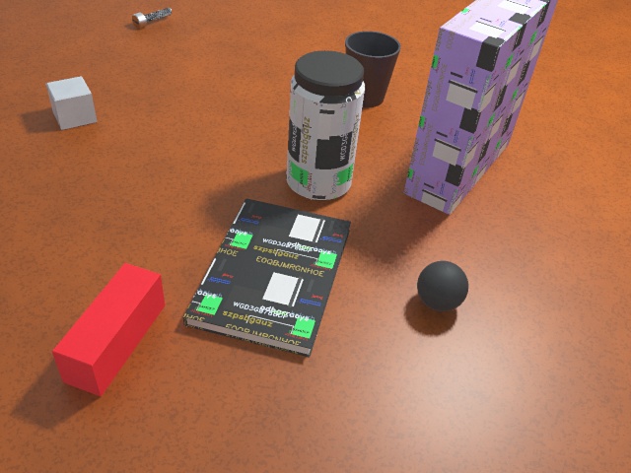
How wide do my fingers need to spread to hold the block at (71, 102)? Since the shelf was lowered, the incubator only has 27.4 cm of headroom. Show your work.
Distance ~ 76.8 cm
Edge pixels: (51, 107), (91, 98)
Size in the image = sqrt((91 - 51)**2 + (107 - 98)**2) = 41 px
Focal length ~ 630 px
Physical size = distance * size in the image / focal length = 76.8 * 41 / 630 = 5.0 cm
